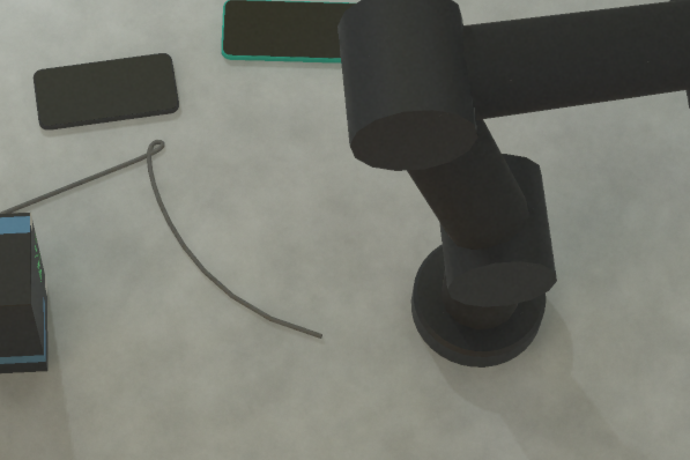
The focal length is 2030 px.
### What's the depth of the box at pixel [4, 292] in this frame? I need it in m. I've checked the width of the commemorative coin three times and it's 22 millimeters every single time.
approx. 1.82 meters

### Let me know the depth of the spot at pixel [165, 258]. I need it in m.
approx. 2.02 meters

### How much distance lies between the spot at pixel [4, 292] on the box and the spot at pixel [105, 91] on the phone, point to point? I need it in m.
approx. 0.34 meters

